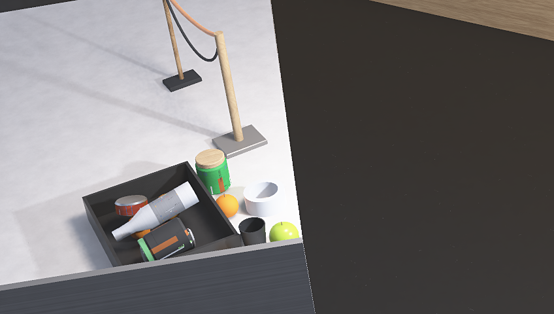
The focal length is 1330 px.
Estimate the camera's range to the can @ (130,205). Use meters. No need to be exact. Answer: about 3.4 m
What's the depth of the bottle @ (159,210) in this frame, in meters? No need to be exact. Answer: about 3.4 m
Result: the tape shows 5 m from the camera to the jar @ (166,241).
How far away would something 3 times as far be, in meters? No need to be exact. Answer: 15 m
